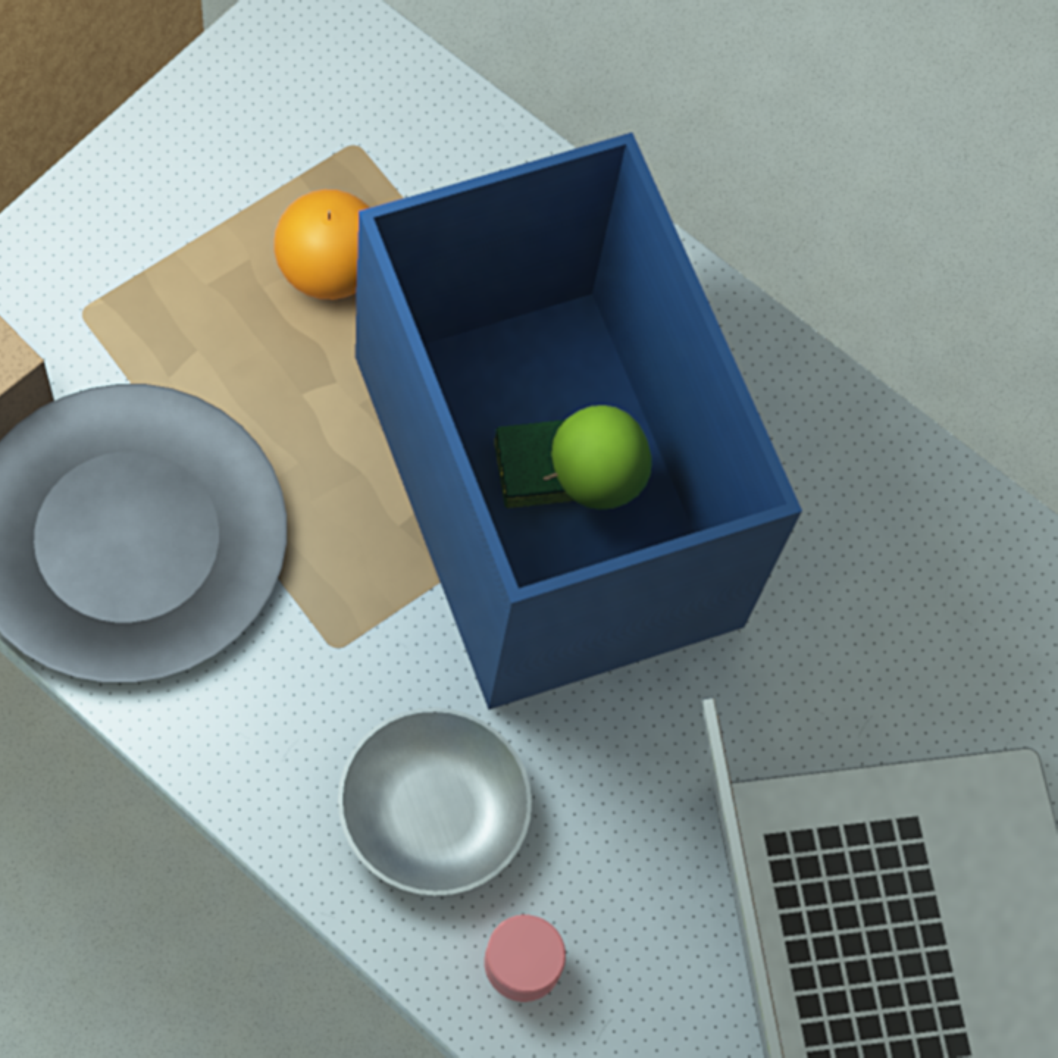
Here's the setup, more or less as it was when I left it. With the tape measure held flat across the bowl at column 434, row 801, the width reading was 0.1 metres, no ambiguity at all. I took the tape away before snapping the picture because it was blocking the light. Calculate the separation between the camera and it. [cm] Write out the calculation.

True size = 10.0 cm (from the question)
Opposite edges: (338, 800), (531, 800)
Apparent size = 531 − 338 = 193 px
Focal length ≈ 2270 px
Depth = focal length × true size / apparent size = 2270 × 10.0 / 193 = 117.6 cm
